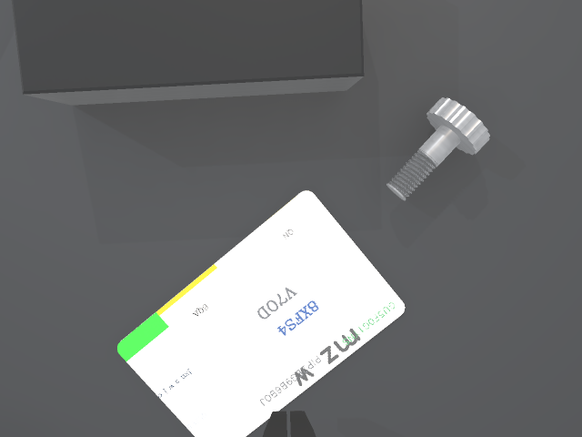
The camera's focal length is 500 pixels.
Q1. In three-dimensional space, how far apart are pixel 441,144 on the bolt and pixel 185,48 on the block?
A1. Approximately 0.078 meters

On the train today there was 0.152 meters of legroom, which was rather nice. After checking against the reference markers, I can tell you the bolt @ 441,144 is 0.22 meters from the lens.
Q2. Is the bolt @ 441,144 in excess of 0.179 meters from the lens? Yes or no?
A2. Yes

